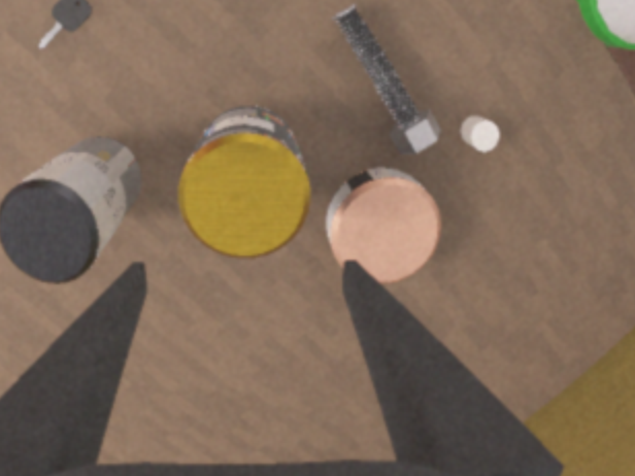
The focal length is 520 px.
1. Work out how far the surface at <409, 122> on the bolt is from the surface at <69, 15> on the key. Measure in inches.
10.2 inches
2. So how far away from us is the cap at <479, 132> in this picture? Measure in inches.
14.5 inches
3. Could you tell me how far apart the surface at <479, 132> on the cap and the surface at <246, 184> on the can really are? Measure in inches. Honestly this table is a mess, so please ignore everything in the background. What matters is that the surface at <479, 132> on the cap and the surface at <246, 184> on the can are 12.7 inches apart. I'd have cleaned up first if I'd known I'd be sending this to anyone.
12.7 inches
